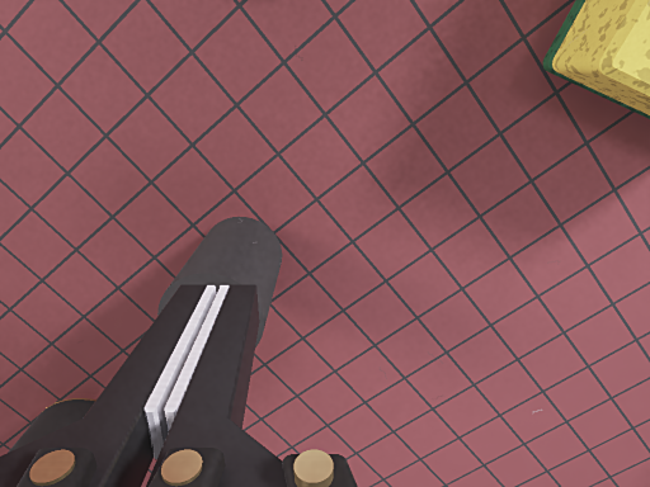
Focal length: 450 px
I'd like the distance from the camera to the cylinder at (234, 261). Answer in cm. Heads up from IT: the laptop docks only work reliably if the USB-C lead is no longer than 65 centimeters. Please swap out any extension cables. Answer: 13.3
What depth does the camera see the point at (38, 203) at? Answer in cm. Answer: 16.7
